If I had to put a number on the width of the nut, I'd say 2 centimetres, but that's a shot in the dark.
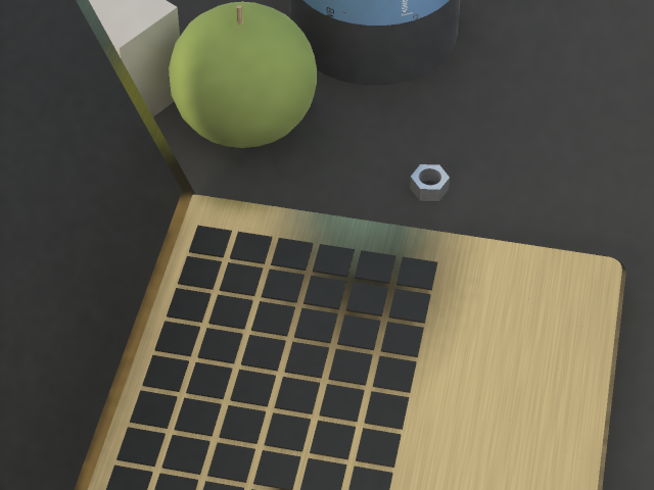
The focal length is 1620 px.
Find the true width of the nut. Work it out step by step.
Depth ≈ 76.4 cm
Edge pixels: (410, 182), (449, 182)
Apparent size = 449 − 410 = 39 px
True size = depth × apparent size / focal length = 76.4 × 39 / 1620 = 1.8 cm
